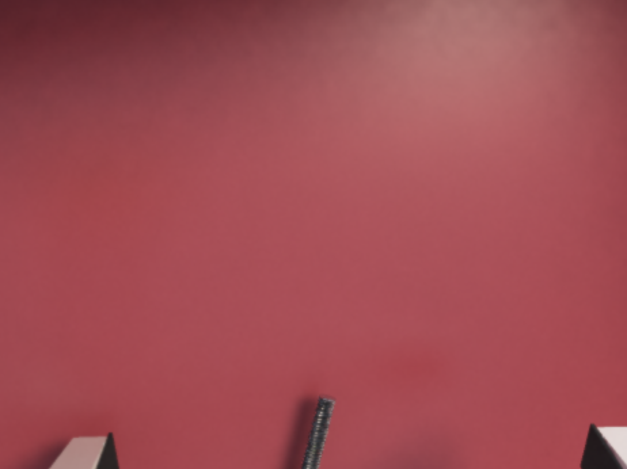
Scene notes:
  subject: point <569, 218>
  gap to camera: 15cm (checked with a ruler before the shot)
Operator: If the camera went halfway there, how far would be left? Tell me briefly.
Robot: Going by the figure you gave, it's 7.5cm.
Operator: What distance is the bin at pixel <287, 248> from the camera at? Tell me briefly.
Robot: It's 13cm away.
